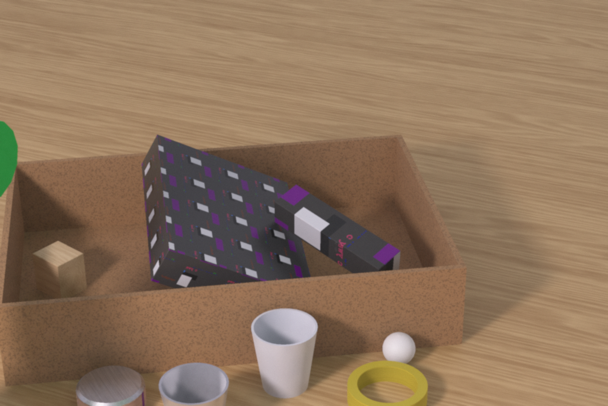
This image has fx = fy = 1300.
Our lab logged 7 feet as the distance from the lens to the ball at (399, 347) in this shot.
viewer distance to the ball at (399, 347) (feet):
7
